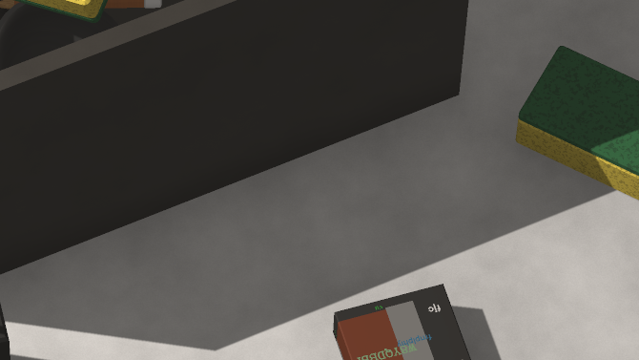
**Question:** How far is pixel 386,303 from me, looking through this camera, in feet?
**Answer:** Depth: 9.7 feet.

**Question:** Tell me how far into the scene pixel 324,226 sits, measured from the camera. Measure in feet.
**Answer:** The camera is 9.9 feet from pixel 324,226.

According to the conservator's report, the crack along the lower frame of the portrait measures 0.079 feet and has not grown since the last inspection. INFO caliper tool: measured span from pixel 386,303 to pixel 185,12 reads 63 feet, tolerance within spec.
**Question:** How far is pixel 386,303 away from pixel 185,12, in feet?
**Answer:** Roughly 0.8 feet. The 63 feet figure must have the wrong number or unit.

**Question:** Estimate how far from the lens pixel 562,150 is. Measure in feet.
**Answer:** Depth: 9.9 feet.

